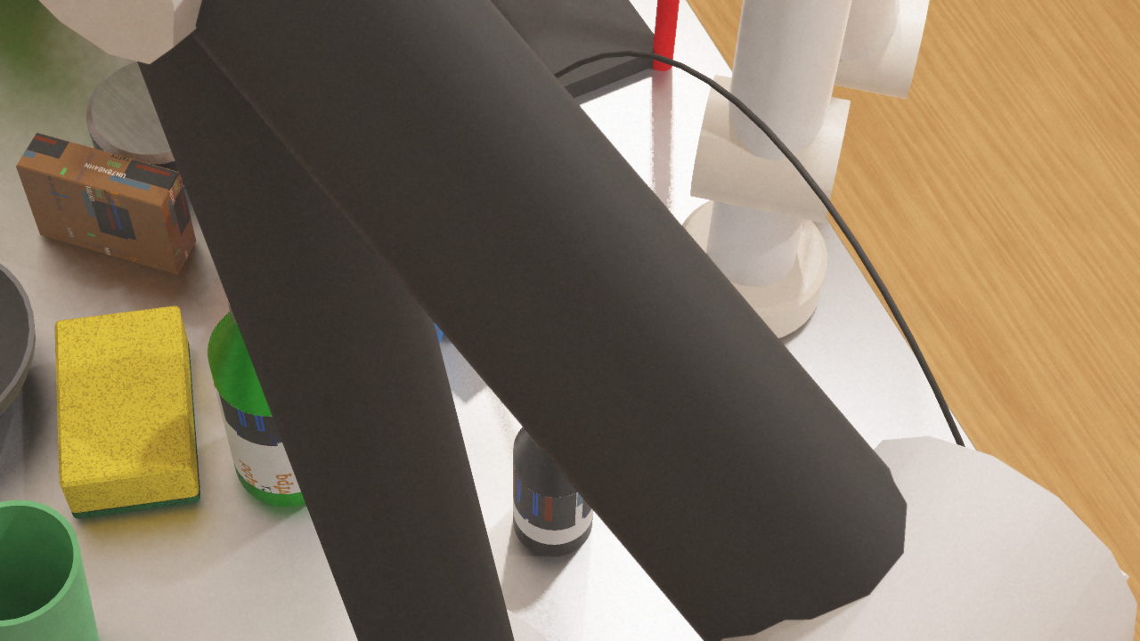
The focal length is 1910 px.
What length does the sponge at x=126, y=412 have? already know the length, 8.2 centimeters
8.2 centimeters.
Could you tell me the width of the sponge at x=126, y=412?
Around 5.4 centimeters.
